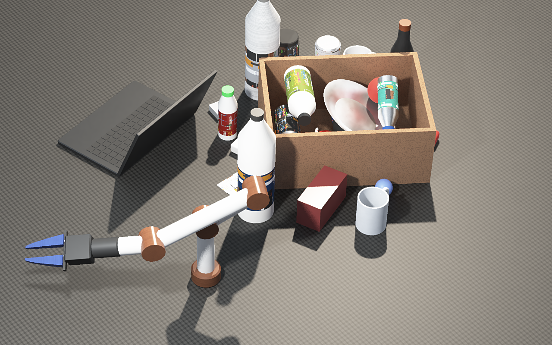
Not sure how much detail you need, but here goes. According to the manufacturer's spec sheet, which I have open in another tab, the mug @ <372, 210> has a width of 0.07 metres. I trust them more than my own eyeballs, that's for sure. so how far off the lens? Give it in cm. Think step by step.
True size ≈ 7.0 cm (your figure)
Endpoints: (356, 209), (387, 211)
Size in pixels = sqrt((387 - 356)^2 + (211 - 209)^2) = 31 px
Focal length ≈ 1500 px
Distance from the camera = focal length * true size / size in pixels = 1500 * 7.0 / 31 = 338.7 cm
